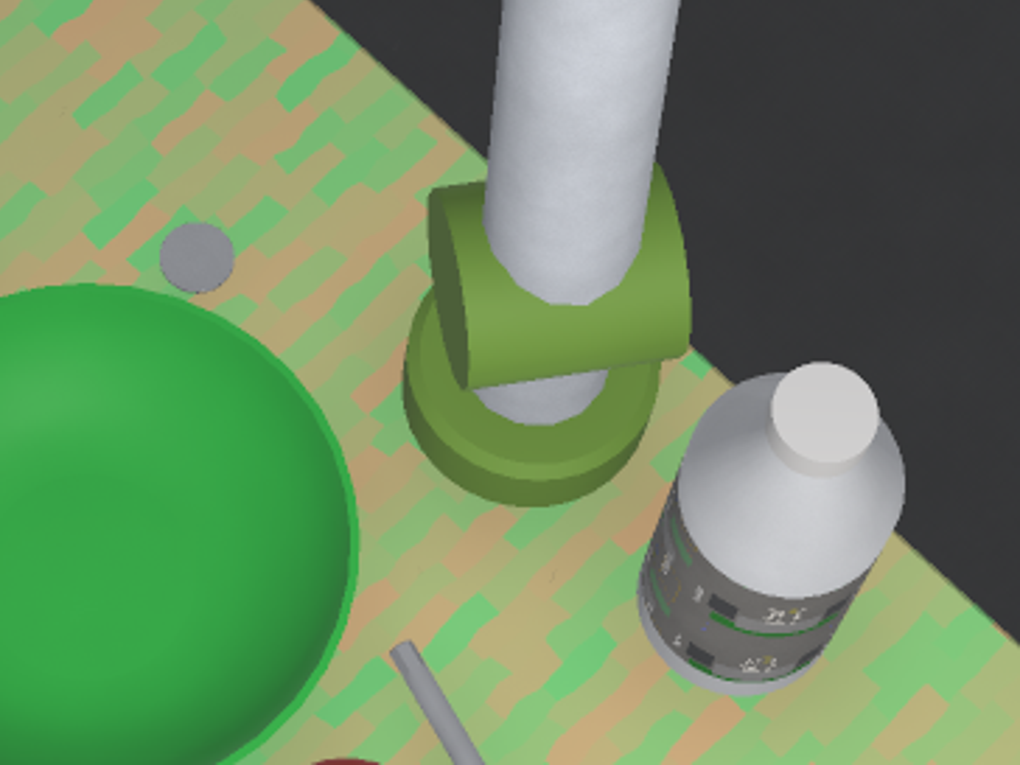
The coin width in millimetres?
Roughly 24 millimetres
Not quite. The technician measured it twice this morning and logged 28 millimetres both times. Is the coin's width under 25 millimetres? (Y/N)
N
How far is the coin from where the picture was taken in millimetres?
Roughly 1464 millimetres
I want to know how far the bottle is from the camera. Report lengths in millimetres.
Roughly 1251 millimetres
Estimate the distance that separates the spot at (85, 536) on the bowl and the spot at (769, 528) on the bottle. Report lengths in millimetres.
Roughly 283 millimetres
